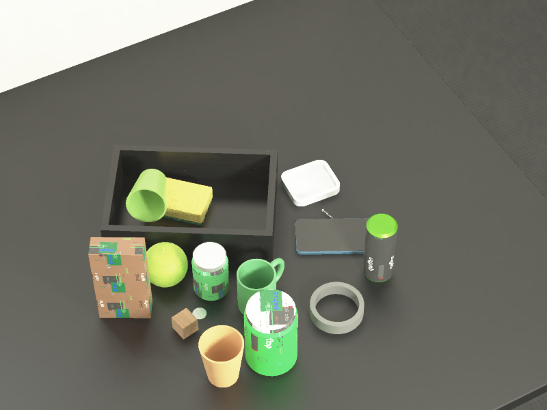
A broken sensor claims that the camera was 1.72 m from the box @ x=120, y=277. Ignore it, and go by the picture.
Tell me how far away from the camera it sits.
That's 2.28 m.
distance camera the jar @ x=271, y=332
Close to 2.19 m.
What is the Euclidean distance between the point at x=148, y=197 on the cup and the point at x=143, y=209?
Roughly 0.04 m in a straight line.
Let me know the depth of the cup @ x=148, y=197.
2.49 m.
